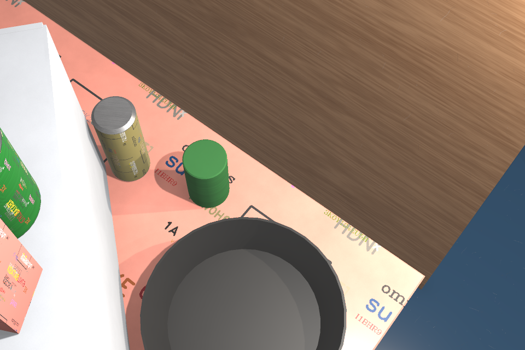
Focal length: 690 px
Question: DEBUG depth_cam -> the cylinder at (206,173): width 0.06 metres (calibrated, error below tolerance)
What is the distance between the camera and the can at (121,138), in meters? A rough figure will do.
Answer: 0.95

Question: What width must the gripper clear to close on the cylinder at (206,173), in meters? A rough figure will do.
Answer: 0.06

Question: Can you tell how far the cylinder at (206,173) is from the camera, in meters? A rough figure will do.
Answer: 0.97

